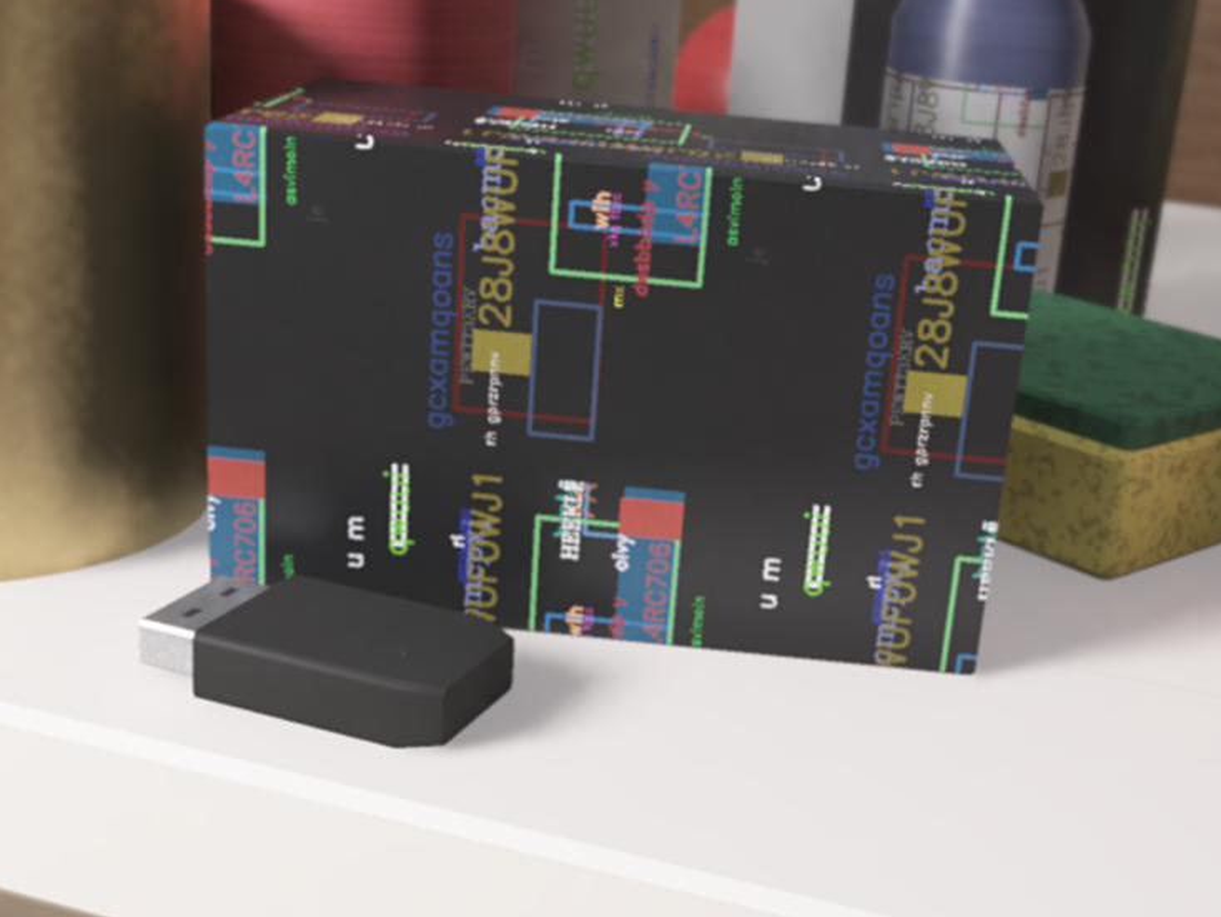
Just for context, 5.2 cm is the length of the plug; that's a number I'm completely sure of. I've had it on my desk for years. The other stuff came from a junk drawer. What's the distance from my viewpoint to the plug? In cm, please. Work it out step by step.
Physical size = 5.2 cm (given)
Opposite edges: (145, 615), (500, 697)
Size in the image = √((500 - 145)² + (697 - 615)²) = 364 px
Focal length ≈ 1850 px
Depth = focal length · physical size / size in the image = 1850 · 5.2 / 364 = 26.4 cm
